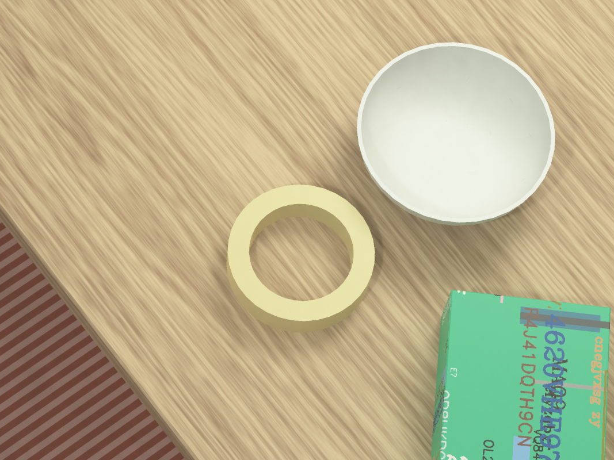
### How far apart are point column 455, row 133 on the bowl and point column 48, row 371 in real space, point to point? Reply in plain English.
Measured in 3D, the distance from point column 455, row 133 on the bowl to point column 48, row 371 is 0.69 meters.

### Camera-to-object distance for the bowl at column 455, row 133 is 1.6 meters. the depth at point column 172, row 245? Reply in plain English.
The depth at point column 172, row 245 is 1.55 meters.

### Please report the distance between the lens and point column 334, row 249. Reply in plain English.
Along the camera's viewing axis, point column 334, row 249 is 1.56 meters out.

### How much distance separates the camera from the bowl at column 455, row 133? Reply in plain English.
The distance between the lens and the bowl at column 455, row 133 is 1.6 meters.

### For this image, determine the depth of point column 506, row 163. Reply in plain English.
The depth at point column 506, row 163 is 1.59 meters.

